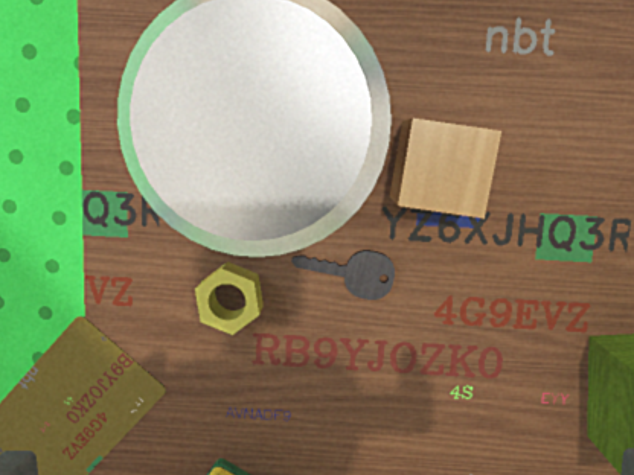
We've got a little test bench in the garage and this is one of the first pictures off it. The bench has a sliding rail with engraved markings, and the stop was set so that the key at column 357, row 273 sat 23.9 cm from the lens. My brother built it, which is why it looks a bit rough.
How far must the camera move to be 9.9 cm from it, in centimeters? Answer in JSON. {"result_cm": 14}
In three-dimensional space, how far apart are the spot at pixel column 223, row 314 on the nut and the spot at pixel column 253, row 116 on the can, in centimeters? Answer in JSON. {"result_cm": 15.4}
